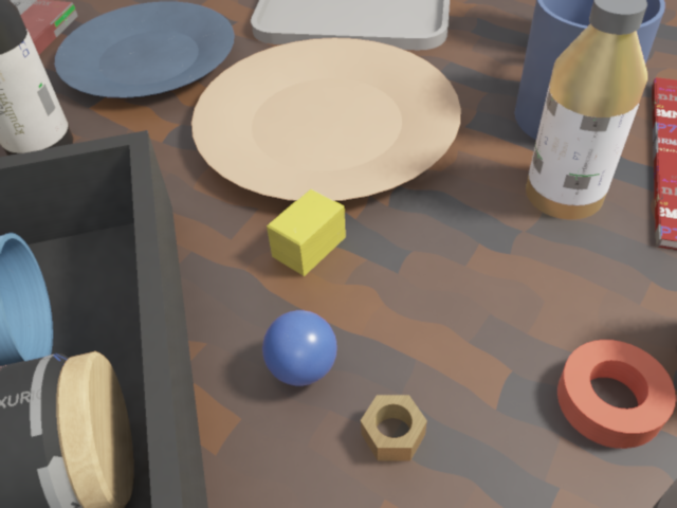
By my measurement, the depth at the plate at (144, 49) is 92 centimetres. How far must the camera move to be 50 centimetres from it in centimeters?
42 centimetres
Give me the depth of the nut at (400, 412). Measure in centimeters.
52.2 centimetres
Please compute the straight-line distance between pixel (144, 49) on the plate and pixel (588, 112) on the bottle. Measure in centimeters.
62.4 centimetres
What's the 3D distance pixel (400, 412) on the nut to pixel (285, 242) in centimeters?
19.5 centimetres
